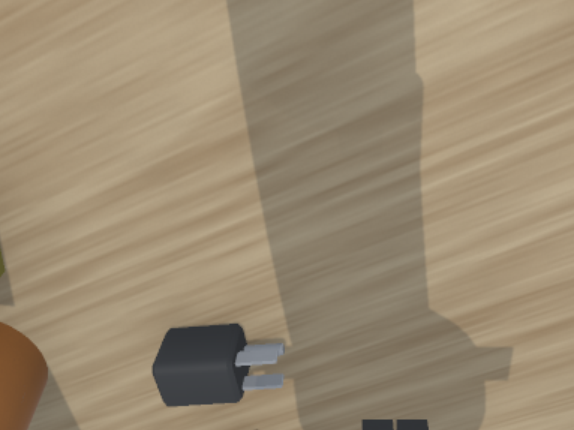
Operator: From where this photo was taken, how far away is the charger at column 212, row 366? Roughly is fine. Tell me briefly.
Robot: Approximately 24 centimeters.
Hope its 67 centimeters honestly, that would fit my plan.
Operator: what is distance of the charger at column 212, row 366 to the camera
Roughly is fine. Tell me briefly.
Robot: Maybe 24 centimeters.
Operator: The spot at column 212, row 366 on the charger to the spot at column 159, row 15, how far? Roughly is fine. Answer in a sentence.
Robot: My estimate is 12 centimeters.
